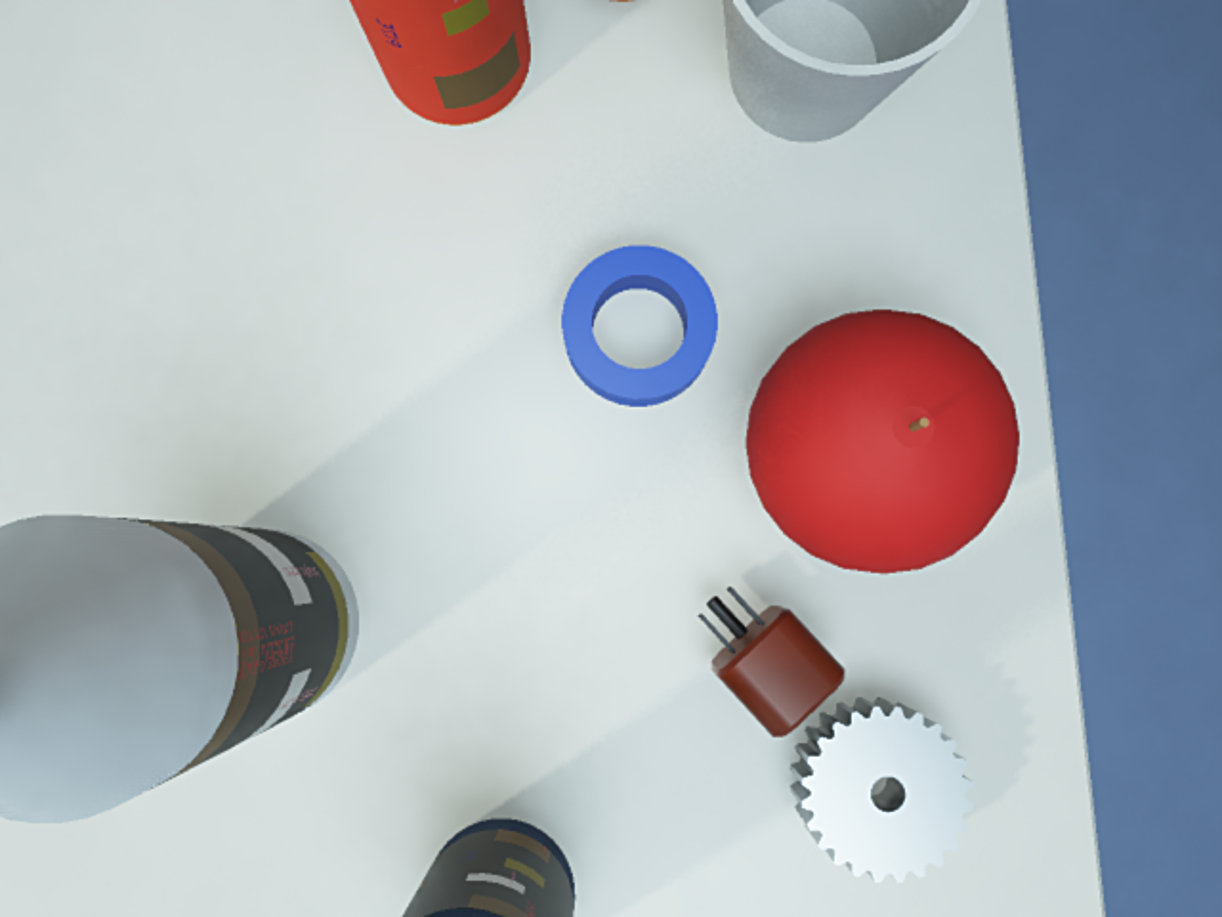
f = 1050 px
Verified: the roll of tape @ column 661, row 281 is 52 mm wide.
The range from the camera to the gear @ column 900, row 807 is 335 mm.
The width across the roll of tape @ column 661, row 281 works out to 52 mm.
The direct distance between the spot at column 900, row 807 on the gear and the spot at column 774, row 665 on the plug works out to 64 mm.
